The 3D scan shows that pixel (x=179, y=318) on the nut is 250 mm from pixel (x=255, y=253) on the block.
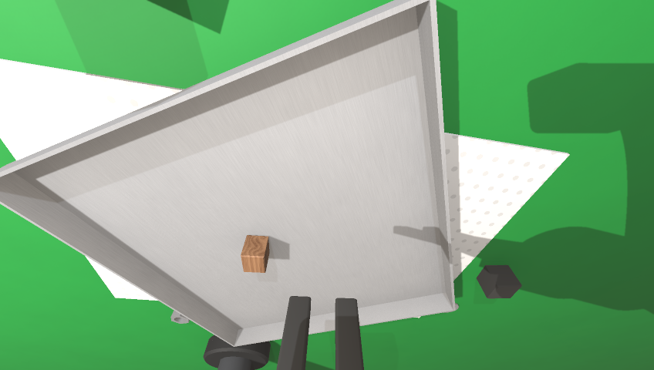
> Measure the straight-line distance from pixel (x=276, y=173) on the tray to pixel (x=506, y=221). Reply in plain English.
I get 250 mm.
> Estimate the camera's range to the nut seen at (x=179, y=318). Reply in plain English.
Depth: 385 mm.
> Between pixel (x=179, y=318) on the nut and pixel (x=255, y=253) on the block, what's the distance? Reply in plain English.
Based on your figure, 250 mm.
